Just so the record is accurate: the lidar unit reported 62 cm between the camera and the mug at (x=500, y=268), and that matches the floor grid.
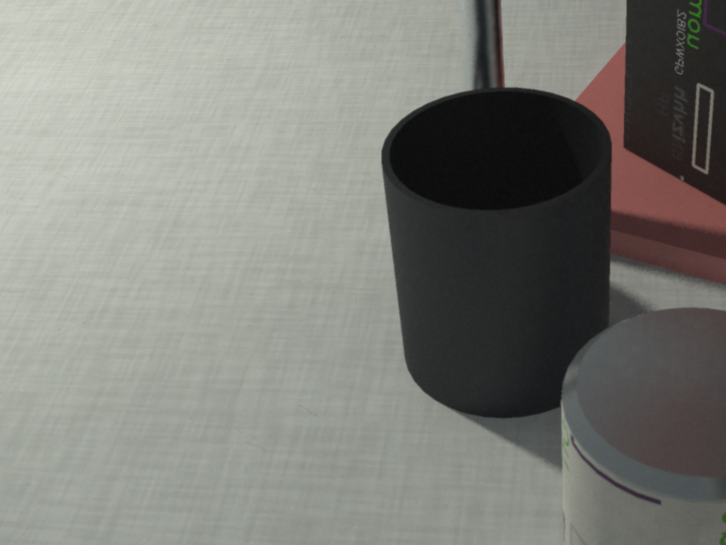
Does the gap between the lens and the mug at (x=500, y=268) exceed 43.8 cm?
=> yes
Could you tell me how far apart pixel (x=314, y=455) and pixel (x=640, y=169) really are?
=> It comes to 29.2 cm.
